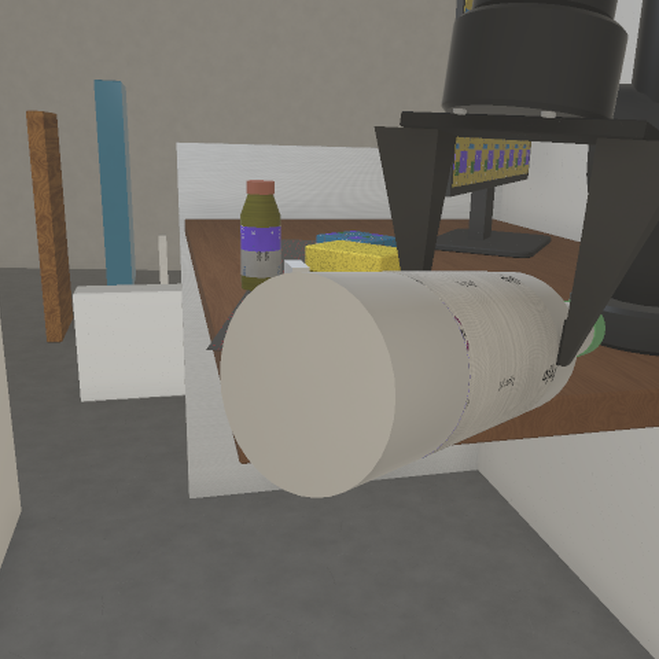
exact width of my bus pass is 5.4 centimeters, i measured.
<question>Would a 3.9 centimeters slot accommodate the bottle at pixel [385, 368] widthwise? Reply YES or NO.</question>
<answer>NO</answer>
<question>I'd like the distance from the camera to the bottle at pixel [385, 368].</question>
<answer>The depth is 16.6 centimeters.</answer>
